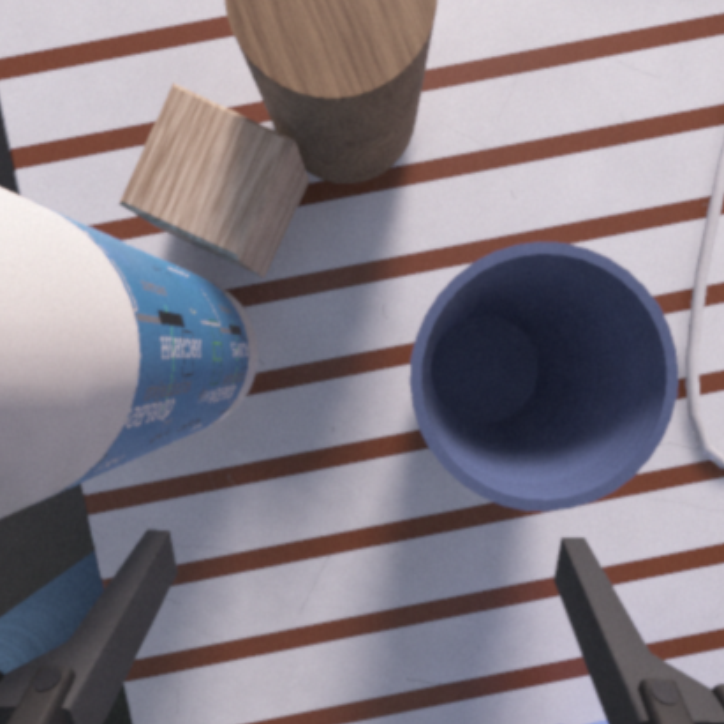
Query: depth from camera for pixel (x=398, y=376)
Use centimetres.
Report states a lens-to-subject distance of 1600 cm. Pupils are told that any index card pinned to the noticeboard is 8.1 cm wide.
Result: It looks closer to 21.3 cm, so I'd double-check that 1600 cm.
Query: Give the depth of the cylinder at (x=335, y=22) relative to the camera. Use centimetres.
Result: About 14.1 cm.
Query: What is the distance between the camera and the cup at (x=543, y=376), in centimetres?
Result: About 20.3 cm.
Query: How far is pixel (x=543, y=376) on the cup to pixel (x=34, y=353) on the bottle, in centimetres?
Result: About 17 cm.
